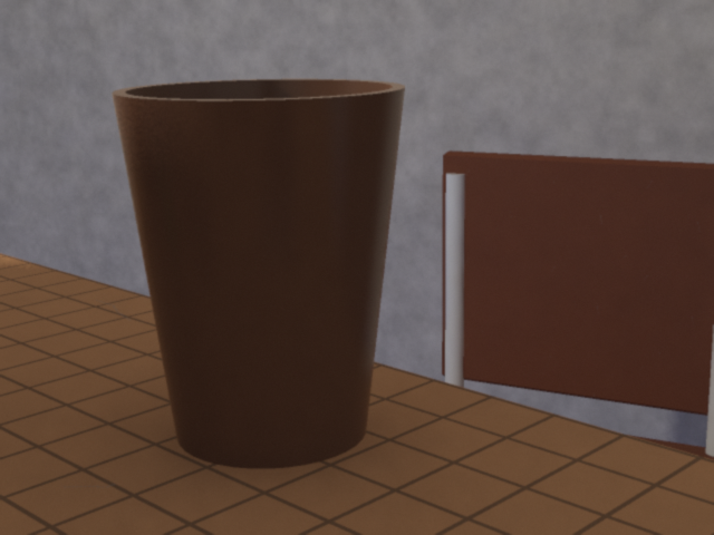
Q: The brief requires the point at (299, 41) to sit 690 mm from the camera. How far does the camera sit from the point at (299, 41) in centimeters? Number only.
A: 242.3
